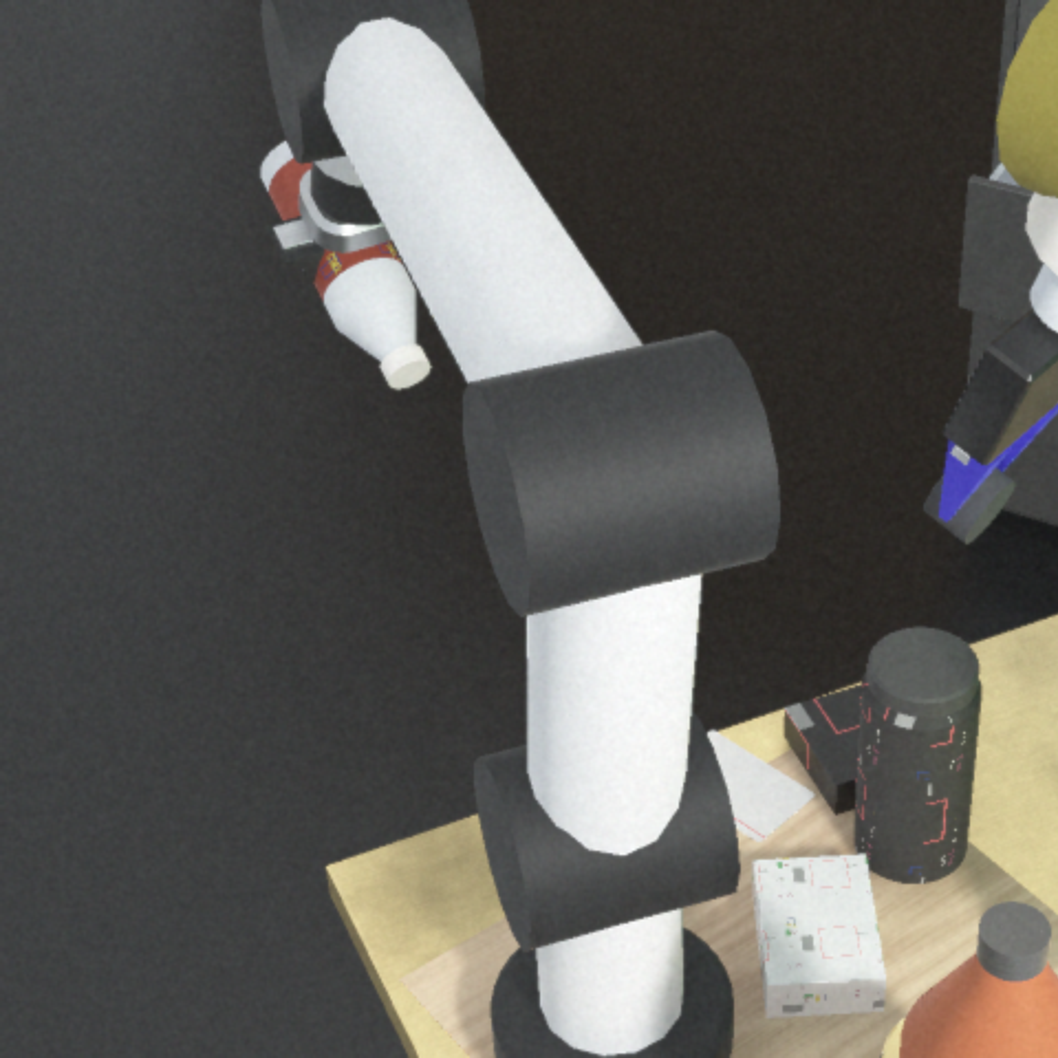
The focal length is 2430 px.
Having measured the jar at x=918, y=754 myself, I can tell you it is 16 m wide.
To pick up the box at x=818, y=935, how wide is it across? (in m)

0.07 m

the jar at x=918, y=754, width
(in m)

I think there's been a mix-up: it looks like 0.07 m, not 16 m.

